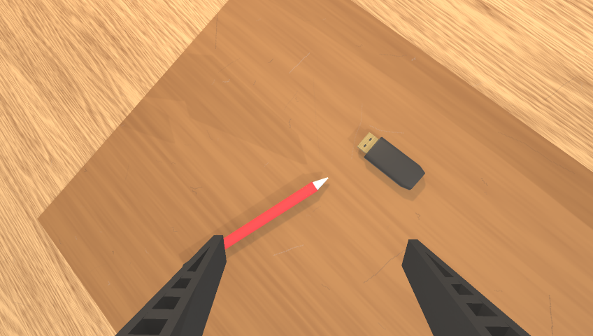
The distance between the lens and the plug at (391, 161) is 16.8 cm.
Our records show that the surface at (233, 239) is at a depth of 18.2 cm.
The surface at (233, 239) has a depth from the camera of 18.2 cm.
